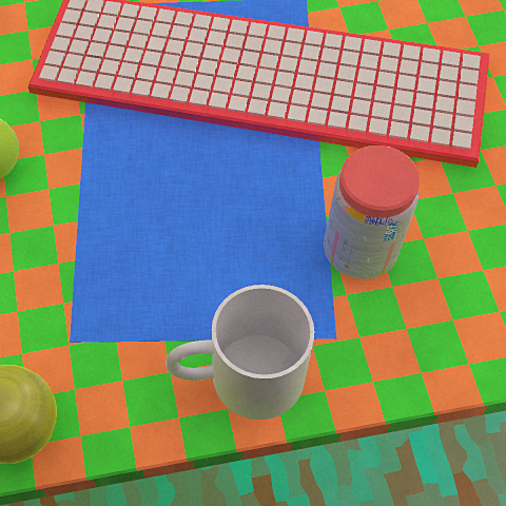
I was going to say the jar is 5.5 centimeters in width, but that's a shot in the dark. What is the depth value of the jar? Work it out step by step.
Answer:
Real span ≈ 6.2 cm
Endpoints: (332, 199), (408, 224)
Apparent span = √((408 - 332)² + (224 - 199)²) = 80 px
Focal length ≈ 900 px
Depth = focal length × real span / apparent span = 900 × 6.2 / 80 = 69.8 cm
